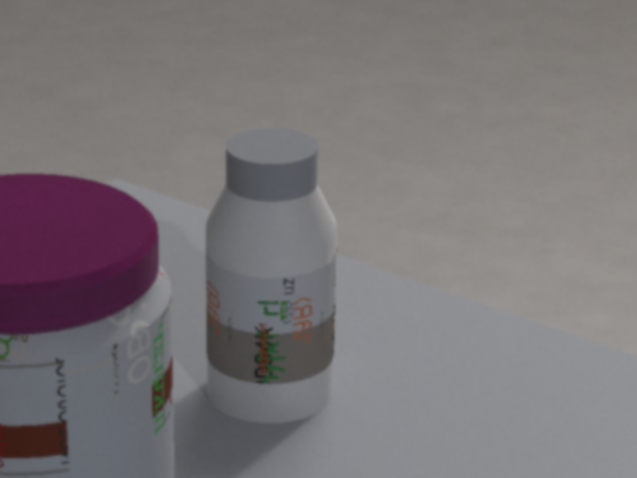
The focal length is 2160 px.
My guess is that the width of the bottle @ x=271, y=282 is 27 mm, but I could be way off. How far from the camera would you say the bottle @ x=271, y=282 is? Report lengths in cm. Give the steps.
Real span ≈ 4.2 cm
Endpoints: (206, 275), (335, 275)
Apparent span = 335 - 206 = 129 px
Distance = focal length × real span / apparent span = 2160 × 4.2 / 129 = 70.3 cm
